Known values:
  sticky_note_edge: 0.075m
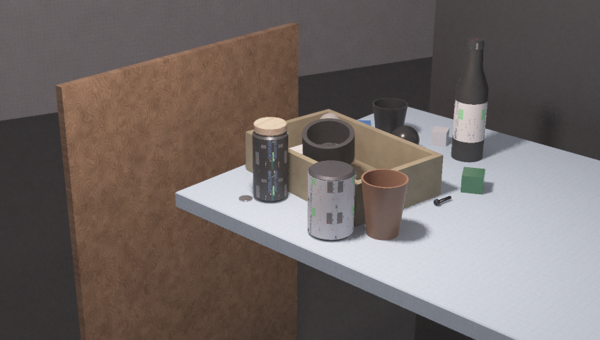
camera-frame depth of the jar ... 1.6m
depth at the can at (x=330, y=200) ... 1.4m
